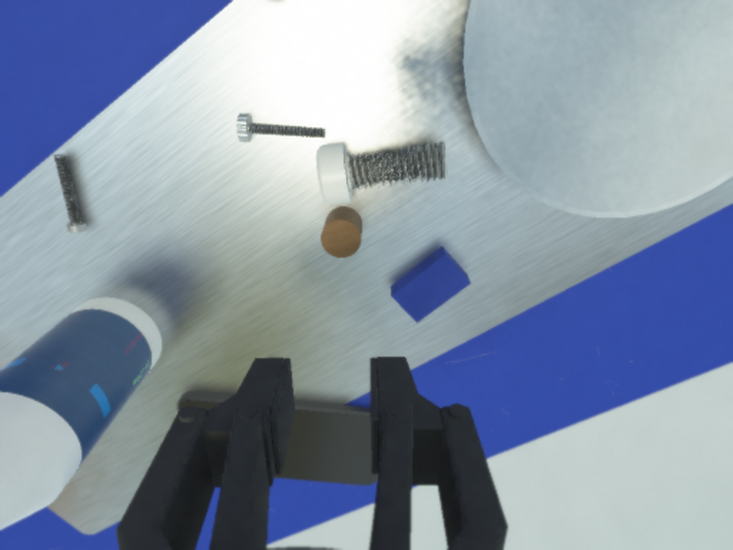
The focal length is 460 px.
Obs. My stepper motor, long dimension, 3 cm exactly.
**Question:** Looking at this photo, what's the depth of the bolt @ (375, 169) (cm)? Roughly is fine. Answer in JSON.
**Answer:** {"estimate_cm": 23}

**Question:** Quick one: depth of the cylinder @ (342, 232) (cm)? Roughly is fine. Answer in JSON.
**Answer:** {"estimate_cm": 24}

